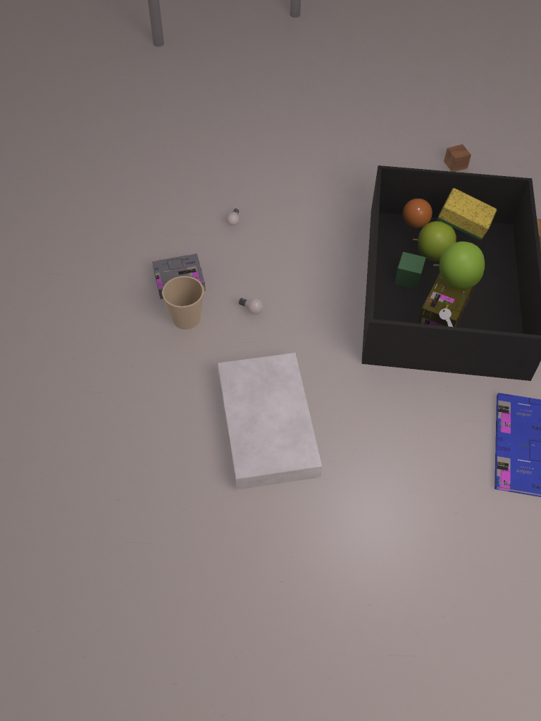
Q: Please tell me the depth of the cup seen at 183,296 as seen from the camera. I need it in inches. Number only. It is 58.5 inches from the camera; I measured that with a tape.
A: 58.5
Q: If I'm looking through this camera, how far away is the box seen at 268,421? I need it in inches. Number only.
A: 51.7
